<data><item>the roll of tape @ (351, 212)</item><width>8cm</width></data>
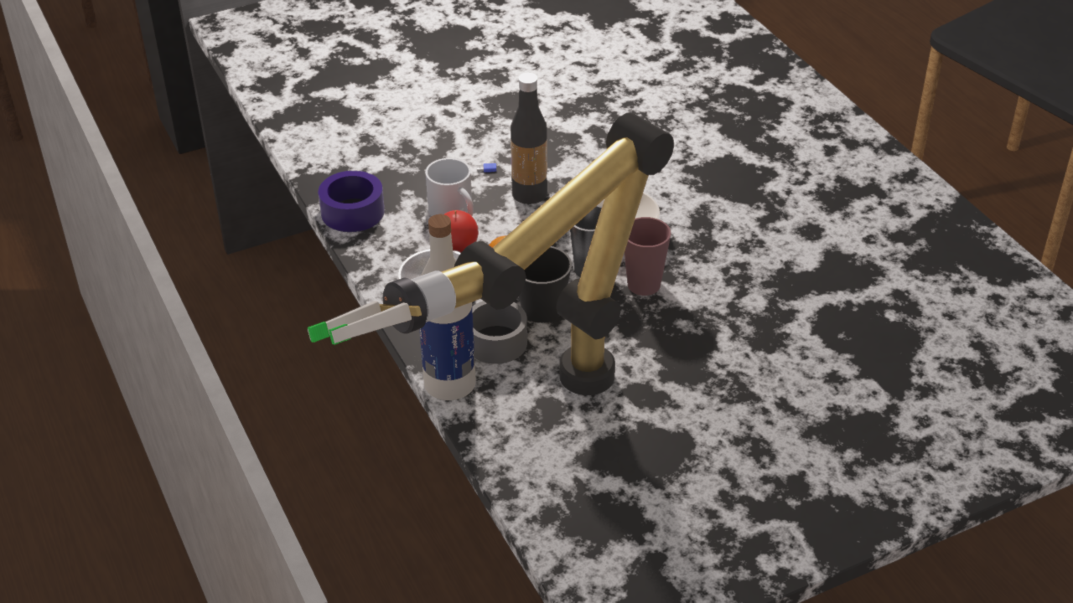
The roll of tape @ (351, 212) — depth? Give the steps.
Real size = 8.0 cm (as stated)
Opposite edges: (319, 204), (382, 198)
Apparent size = √((382 − 319)² + (204 − 198)²) = 63 px
Focal length ≈ 1510 px
Depth = focal length × real size / apparent size = 1510 × 8.0 / 63 = 191.7 cm
